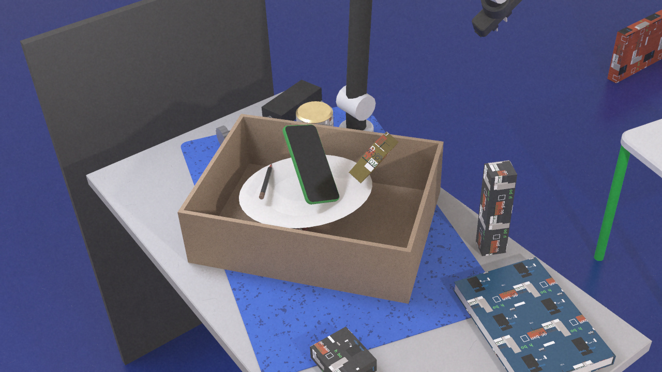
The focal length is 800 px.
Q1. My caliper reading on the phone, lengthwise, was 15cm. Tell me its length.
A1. 15cm

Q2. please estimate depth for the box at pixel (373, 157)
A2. 139cm

